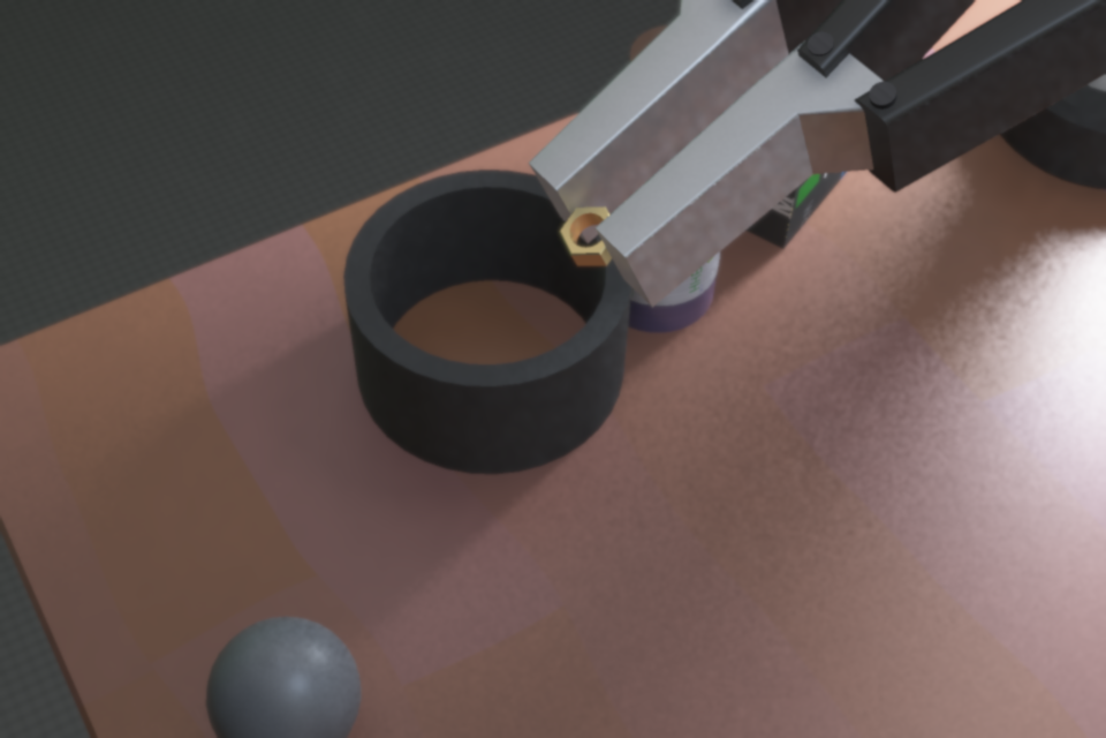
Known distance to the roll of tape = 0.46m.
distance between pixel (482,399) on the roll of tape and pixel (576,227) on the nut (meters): 0.19
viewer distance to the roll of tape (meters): 0.46
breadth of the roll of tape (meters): 0.09
